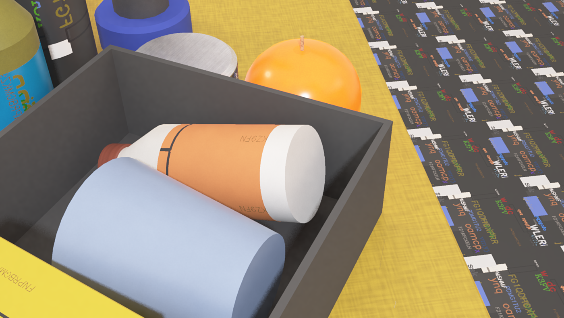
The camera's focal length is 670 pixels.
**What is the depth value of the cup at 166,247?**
31.2 cm.

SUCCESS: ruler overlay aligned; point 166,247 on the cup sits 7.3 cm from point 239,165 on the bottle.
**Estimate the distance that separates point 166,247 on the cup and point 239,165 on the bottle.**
7.3 cm.

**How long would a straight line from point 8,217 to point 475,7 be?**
240.6 cm.

